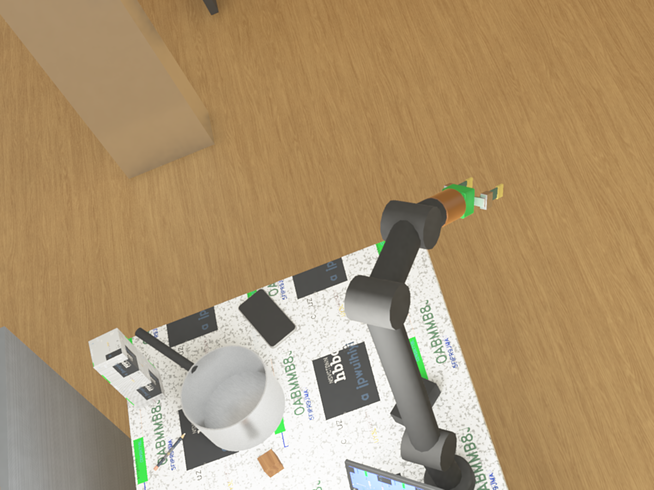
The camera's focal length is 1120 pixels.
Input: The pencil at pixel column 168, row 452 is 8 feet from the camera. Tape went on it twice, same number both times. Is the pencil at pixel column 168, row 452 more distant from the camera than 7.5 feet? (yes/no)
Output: yes
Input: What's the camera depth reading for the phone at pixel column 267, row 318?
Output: 8.4 feet
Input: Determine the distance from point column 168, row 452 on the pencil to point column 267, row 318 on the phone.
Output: 1.2 feet
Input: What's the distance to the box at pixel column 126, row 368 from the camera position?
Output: 7.9 feet
